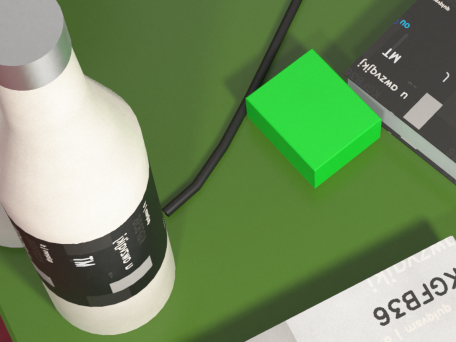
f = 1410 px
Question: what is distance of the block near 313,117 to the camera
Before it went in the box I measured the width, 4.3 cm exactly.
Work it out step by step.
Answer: Real size ≈ 4.3 cm, as given
Edges: (275, 75), (352, 158)
Size in the image = √((352 - 275)² + (158 - 75)²) = 113 px
Depth = focal length · real size / size in the image = 1410 · 4.3 / 113 = 53.7 cm
